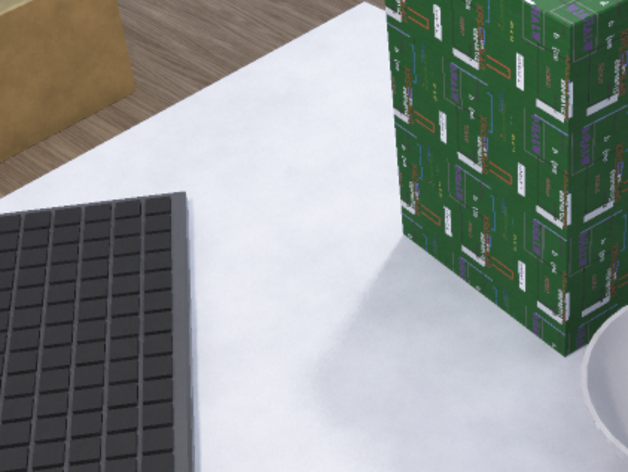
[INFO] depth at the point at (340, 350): 83.8cm.
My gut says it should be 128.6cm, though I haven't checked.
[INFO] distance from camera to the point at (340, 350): 83.8cm.
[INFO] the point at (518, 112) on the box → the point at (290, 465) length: 22cm.
